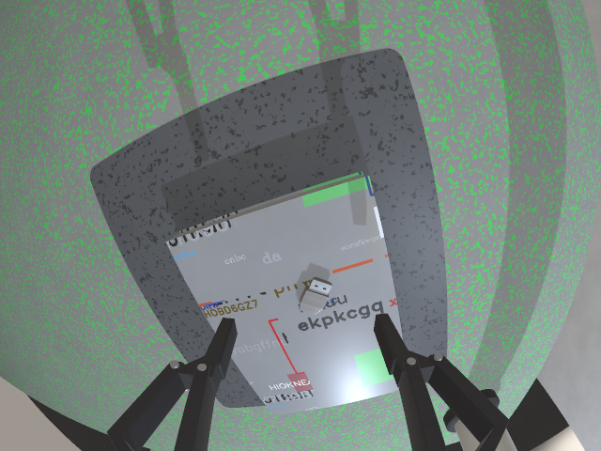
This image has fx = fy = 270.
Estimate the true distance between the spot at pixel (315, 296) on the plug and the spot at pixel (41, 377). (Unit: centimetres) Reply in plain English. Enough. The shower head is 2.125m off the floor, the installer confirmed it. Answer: Straight line: 66.2 centimetres.
